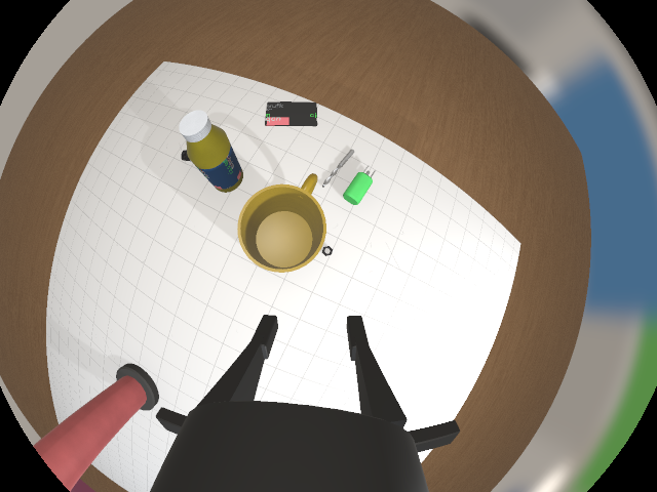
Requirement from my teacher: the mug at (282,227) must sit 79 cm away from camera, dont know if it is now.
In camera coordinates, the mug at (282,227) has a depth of 30.1 cm.
